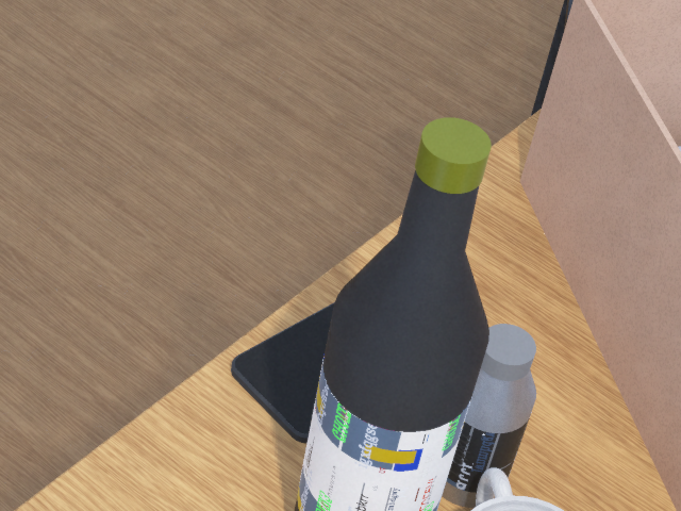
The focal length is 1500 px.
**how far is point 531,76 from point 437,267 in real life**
214cm

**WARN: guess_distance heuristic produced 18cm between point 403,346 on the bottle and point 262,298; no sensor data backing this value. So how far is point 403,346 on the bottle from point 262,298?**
159.3cm

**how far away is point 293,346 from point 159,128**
162.7cm

